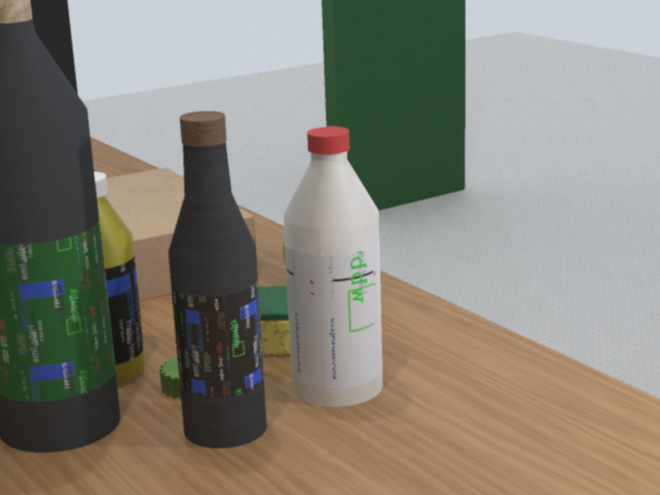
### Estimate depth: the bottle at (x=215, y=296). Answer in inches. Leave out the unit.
32.2

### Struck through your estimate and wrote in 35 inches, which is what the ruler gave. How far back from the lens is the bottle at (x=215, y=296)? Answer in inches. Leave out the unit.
35

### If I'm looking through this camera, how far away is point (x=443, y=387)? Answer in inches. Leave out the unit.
40

